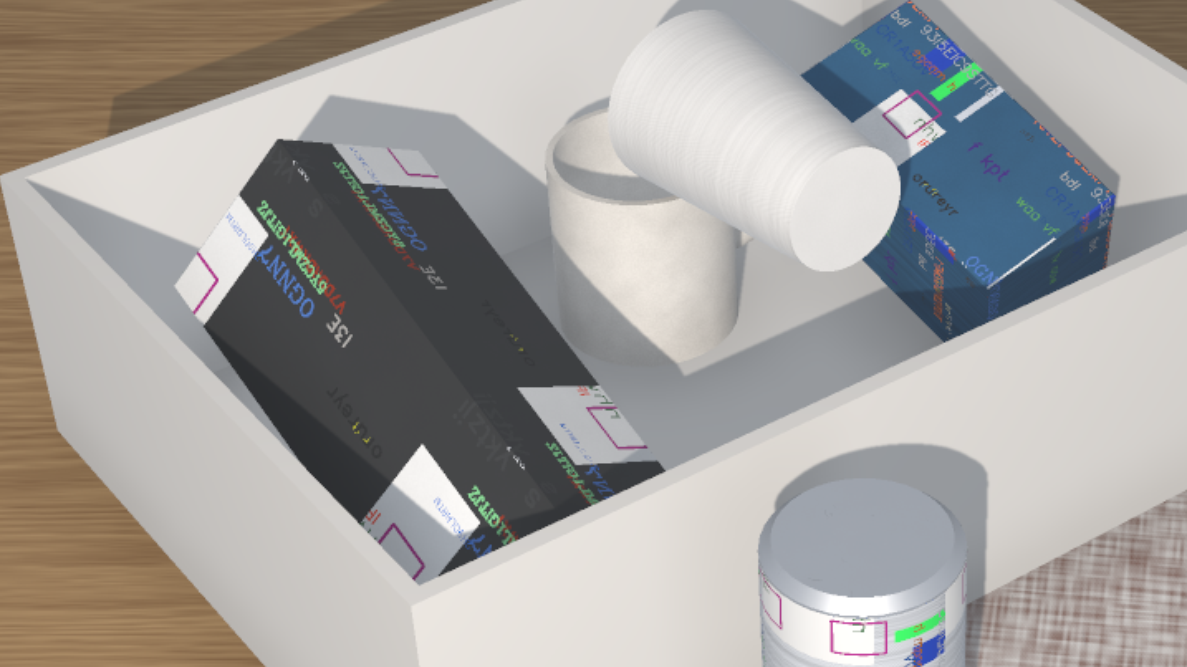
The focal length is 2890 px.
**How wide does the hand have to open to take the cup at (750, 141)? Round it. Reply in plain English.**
The cup at (750, 141) measures 6 centimeters across.

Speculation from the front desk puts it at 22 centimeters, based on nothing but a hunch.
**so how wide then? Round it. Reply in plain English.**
Width-wise, the cup at (750, 141) comes in at 6 centimeters.

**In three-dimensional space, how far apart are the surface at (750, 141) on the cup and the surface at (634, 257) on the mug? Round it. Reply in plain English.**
The distance from the surface at (750, 141) on the cup to the surface at (634, 257) on the mug is 11 centimeters.

